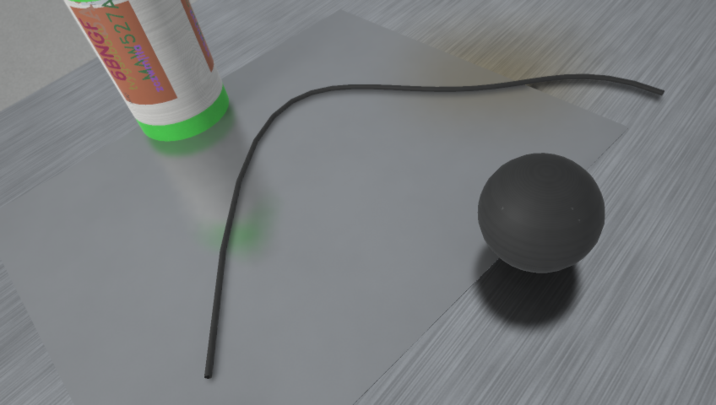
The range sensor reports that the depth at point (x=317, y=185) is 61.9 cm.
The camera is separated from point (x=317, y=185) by 61.9 cm.
